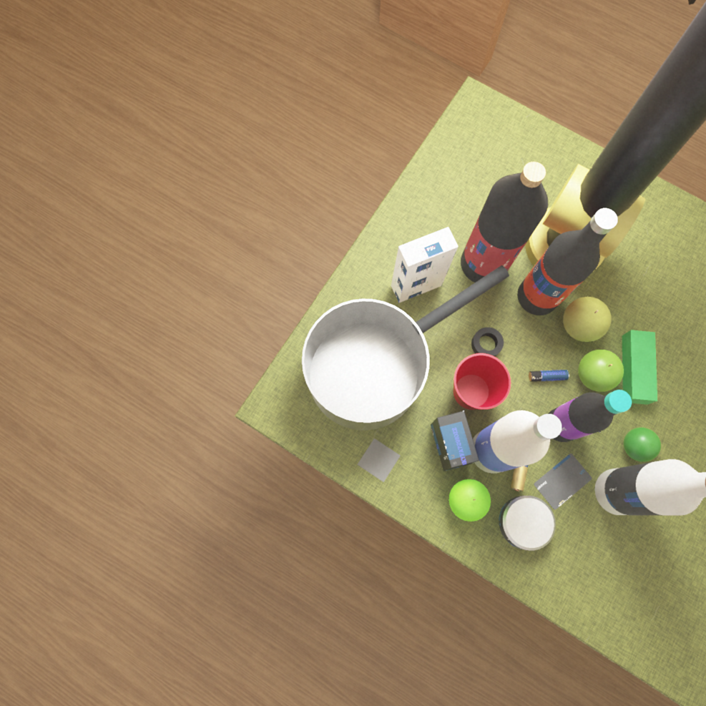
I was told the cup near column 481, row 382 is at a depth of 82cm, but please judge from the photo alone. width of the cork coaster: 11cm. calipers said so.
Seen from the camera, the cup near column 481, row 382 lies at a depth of 107cm.
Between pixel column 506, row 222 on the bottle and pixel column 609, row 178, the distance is 16cm.
